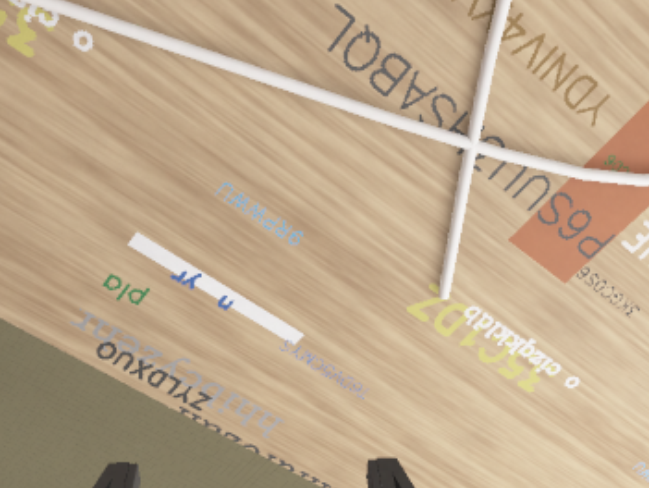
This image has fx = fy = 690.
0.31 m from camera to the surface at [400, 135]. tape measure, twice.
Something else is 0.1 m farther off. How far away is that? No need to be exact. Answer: 0.41 m
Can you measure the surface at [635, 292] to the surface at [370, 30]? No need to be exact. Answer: 0.2 m
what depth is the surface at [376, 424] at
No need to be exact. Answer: 0.39 m
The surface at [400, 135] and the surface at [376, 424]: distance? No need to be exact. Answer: 0.17 m
